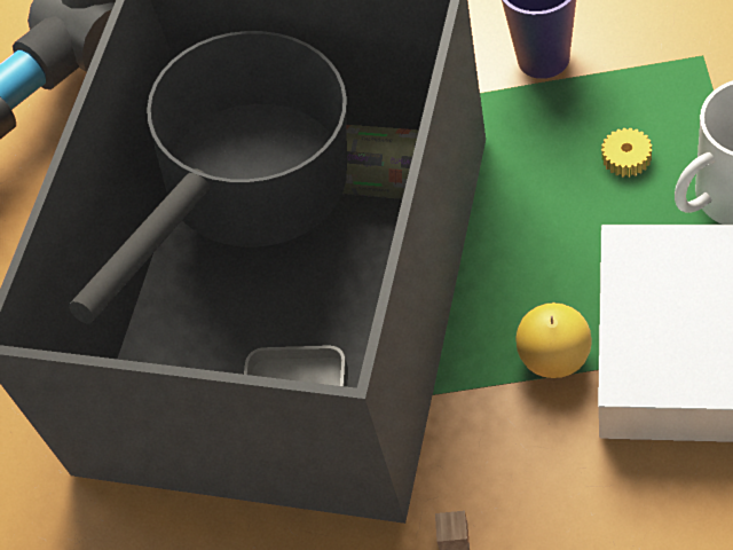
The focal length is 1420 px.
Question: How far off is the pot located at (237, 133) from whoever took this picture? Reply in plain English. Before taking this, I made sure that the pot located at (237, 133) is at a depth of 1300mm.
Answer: It's 1300mm away.

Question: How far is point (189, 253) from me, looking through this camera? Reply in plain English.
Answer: That's 1334mm.

